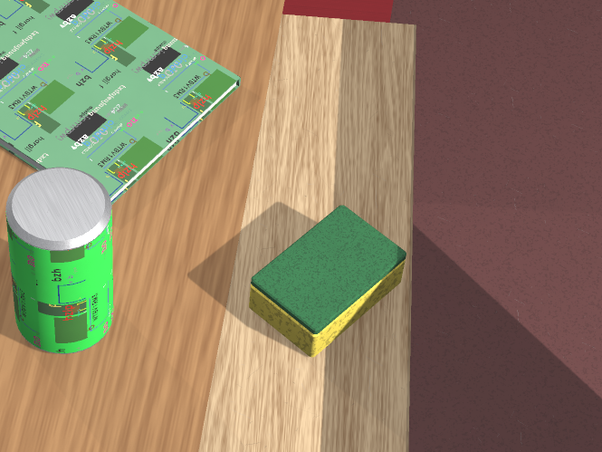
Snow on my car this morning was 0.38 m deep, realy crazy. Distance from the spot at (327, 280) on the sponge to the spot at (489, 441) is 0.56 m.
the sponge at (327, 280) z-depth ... 0.903 m
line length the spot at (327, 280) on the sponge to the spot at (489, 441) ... 0.56 m
